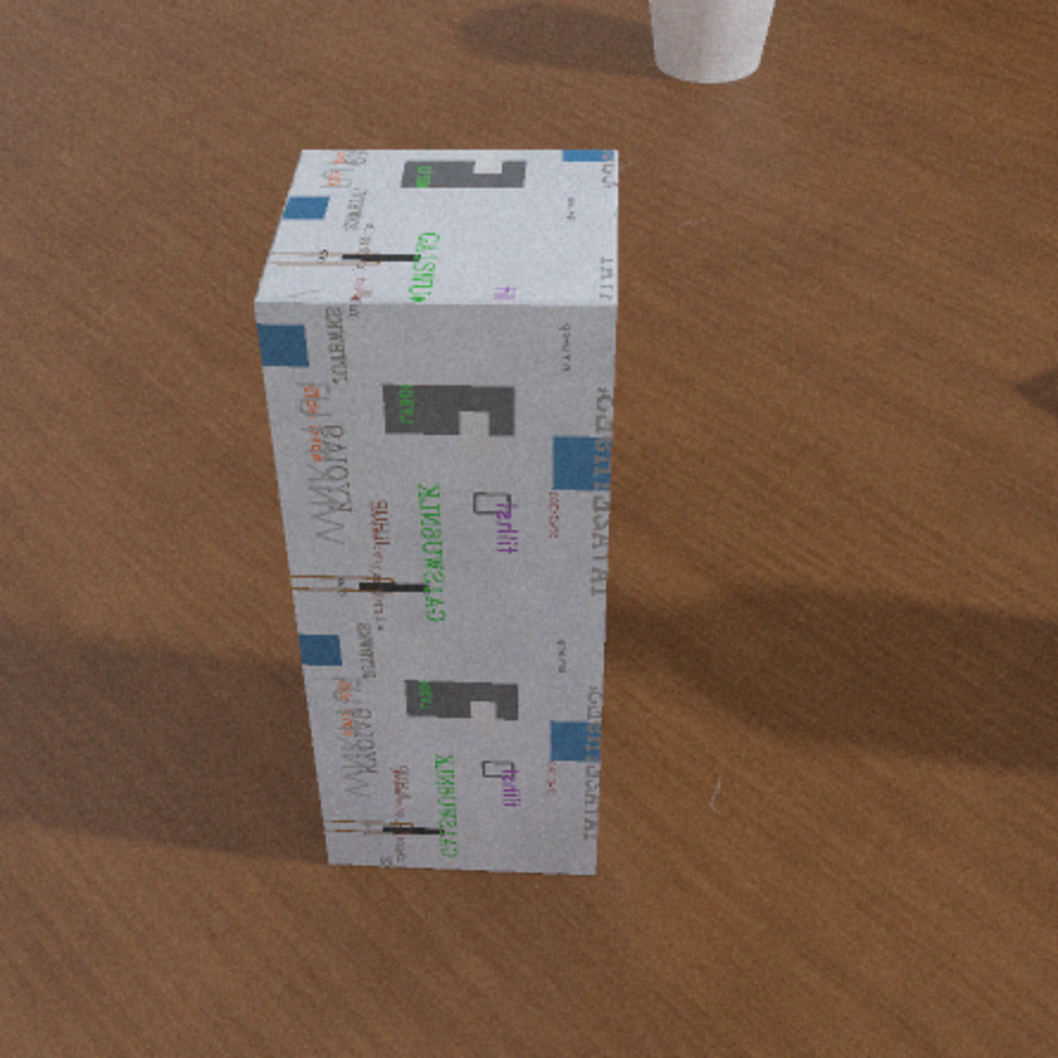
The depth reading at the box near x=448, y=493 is 14.7 in.
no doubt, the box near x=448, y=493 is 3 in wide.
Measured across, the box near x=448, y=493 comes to 3 in.
